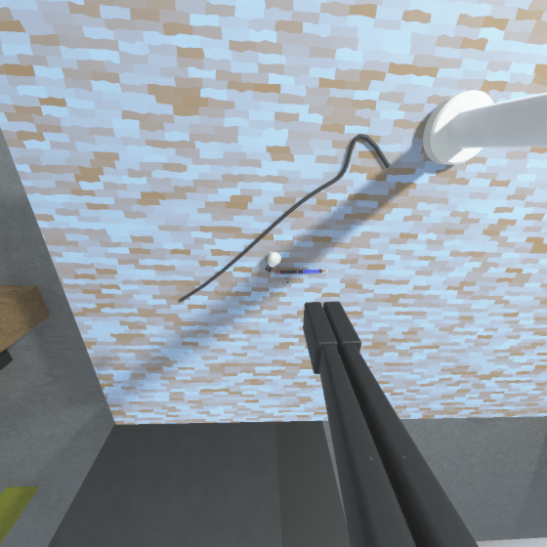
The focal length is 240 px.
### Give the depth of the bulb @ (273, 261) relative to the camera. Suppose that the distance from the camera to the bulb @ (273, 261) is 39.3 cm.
The z-distance from the camera to the bulb @ (273, 261) is 39.3 cm.

